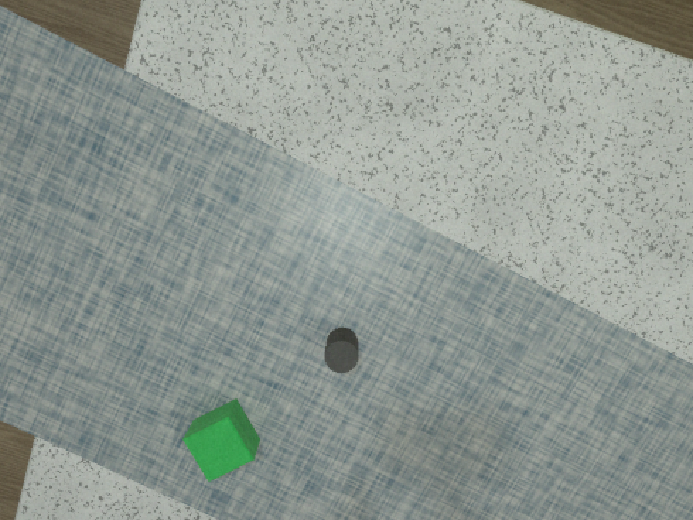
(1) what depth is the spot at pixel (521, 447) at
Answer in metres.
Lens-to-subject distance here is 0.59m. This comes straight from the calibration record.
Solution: 0.59
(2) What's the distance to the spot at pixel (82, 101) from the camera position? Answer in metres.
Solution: 0.545
